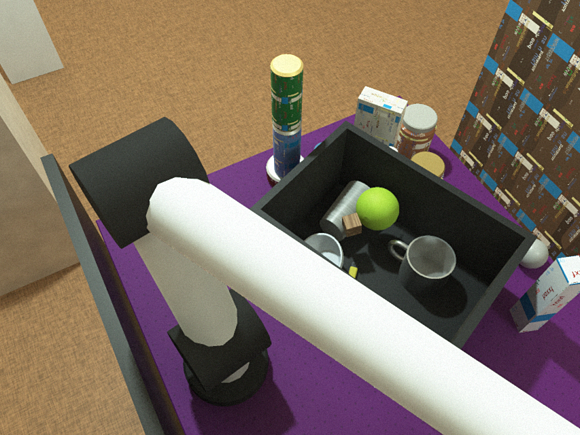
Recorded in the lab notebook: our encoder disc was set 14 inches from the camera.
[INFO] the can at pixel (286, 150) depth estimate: 38 inches
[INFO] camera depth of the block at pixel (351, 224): 35.9 inches
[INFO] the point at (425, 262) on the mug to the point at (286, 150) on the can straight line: 13.2 inches
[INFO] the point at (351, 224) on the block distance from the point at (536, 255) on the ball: 13.4 inches
